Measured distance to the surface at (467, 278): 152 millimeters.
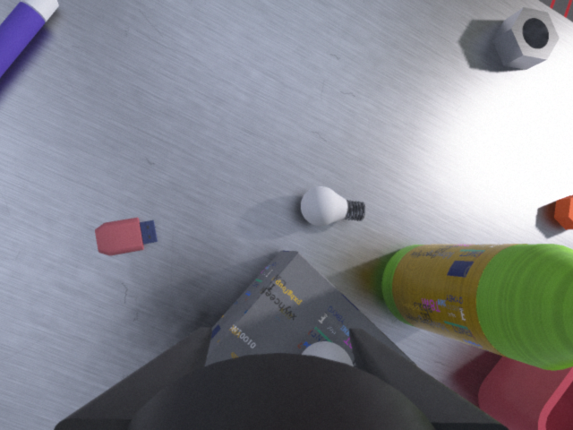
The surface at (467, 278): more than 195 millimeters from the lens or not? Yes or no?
No.
